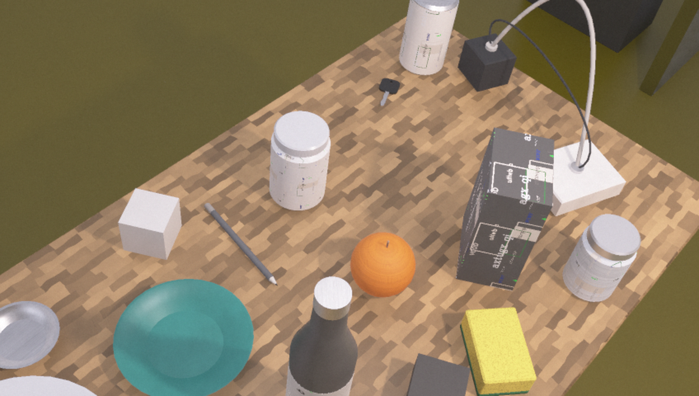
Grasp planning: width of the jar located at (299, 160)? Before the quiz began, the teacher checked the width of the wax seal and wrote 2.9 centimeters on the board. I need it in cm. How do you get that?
Distance ≈ 91.0 cm
Endpoints: (271, 159), (327, 162)
Size in pixels = √((327 − 271)² + (162 − 159)²) = 56 px
Focal length ≈ 790 px
Actual size = distance × size in pixels / focal length = 91.0 × 56 / 790 = 6.5 cm
